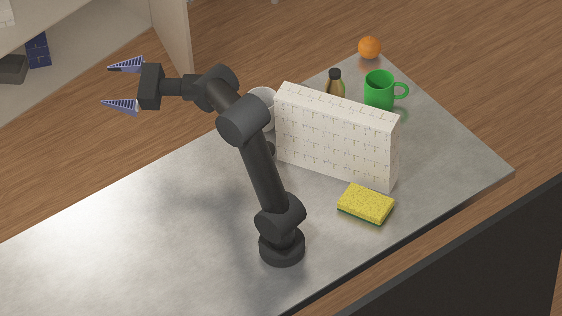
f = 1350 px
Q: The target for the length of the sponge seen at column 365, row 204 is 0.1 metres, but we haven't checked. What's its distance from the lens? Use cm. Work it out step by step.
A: Physical size ≈ 11.8 cm
Endpoints: (342, 194), (389, 214)
Size in pixels = √((389 - 342)² + (214 - 194)²) = 51 px
Distance = focal length × physical size / size in pixels = 1350 × 11.8 / 51 = 312.4 cm
